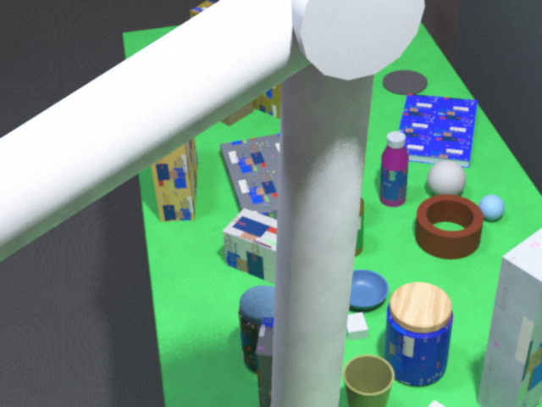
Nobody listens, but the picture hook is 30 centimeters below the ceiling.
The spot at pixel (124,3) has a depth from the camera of 378.8 centimeters.
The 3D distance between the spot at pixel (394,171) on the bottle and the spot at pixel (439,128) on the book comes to 24.3 centimeters.
